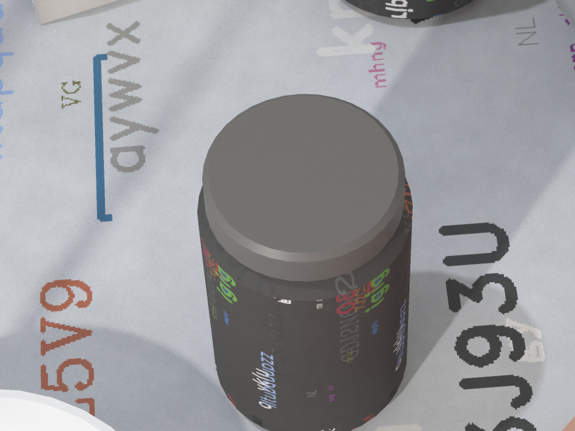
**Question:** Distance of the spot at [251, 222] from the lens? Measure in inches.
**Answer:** 24.1

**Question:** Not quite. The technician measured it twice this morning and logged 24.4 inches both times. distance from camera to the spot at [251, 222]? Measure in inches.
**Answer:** 24.4

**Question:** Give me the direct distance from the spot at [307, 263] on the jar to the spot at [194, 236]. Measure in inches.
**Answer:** 5.9

